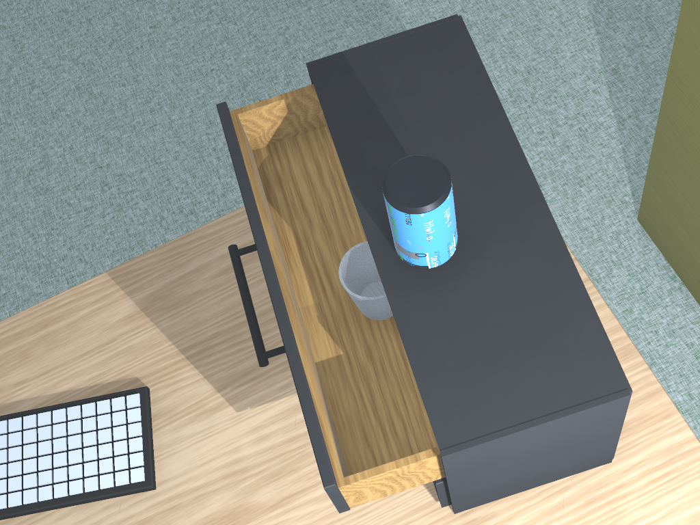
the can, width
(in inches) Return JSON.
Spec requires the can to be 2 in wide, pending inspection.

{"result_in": 2.5}

